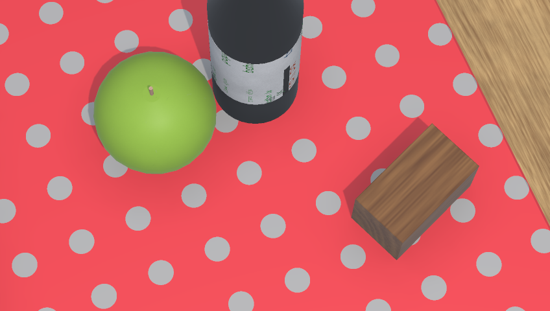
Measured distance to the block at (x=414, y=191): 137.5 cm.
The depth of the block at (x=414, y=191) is 137.5 cm.
